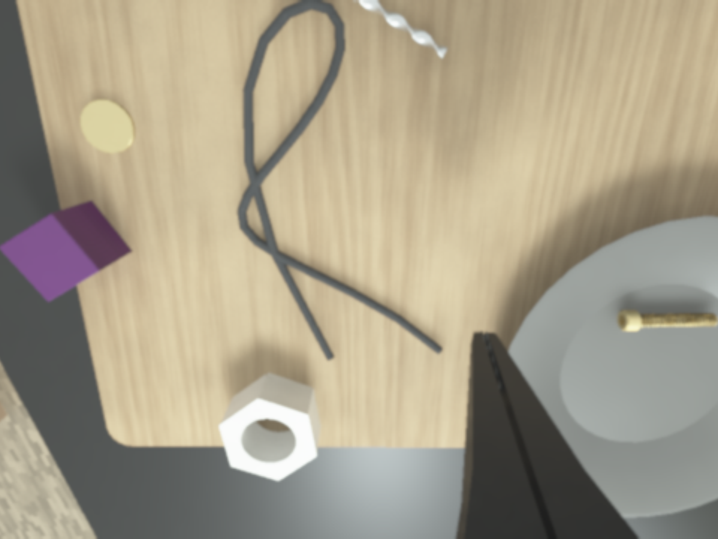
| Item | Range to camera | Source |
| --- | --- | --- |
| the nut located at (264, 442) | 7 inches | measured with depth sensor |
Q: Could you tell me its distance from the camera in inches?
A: 7 inches
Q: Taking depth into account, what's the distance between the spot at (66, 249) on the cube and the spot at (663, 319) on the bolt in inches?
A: 8 inches
